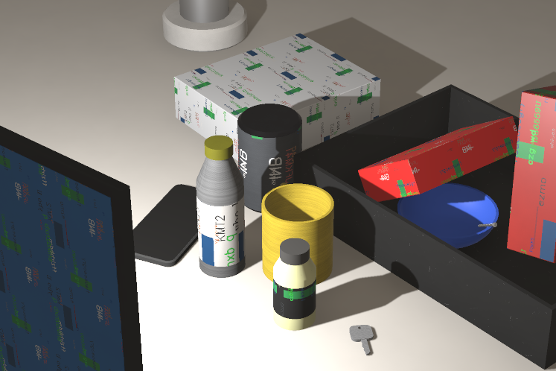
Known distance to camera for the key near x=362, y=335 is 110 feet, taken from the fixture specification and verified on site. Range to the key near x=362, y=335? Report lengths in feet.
Roughly 4.6 feet. The 110 feet figure must have the wrong number or unit.
